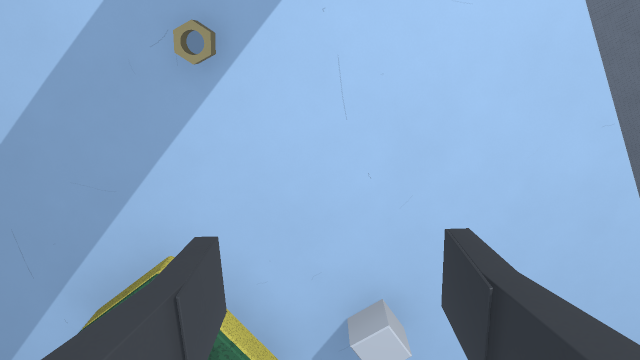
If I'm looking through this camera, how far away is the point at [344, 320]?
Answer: 28 cm
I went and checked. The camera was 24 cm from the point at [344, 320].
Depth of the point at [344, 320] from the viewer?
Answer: 24 cm
